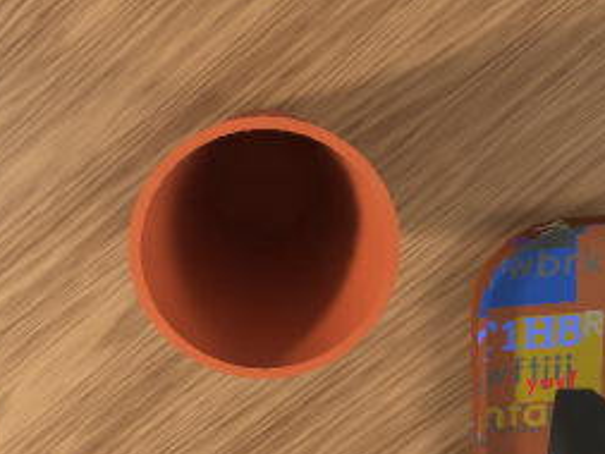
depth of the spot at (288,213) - 33.5 cm.
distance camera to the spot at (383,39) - 32.6 cm.
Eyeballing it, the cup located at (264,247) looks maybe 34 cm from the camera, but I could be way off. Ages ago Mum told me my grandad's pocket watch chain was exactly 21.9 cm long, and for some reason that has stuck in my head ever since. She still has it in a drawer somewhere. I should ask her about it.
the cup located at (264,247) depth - 31.9 cm.
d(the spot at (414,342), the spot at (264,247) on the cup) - 7.8 cm.
